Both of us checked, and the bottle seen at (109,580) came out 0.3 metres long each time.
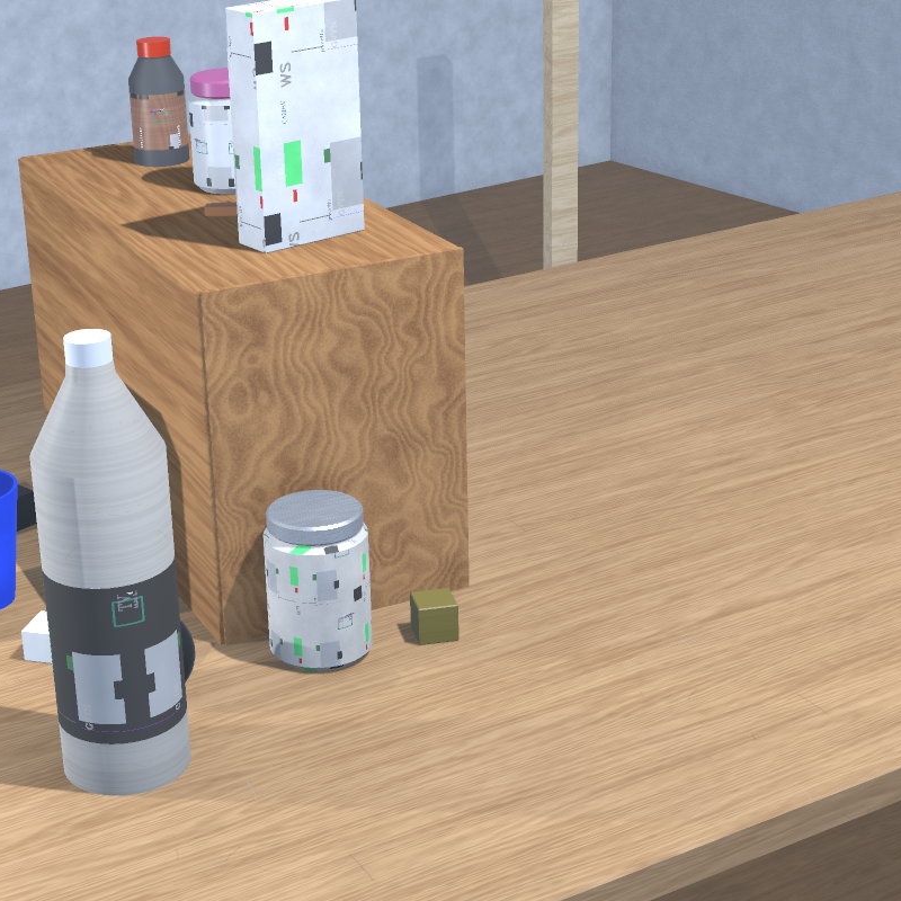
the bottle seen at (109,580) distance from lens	1.2 metres.
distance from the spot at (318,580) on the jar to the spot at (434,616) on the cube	0.1 metres.
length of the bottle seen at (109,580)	0.3 metres.
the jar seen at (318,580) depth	1.3 metres.
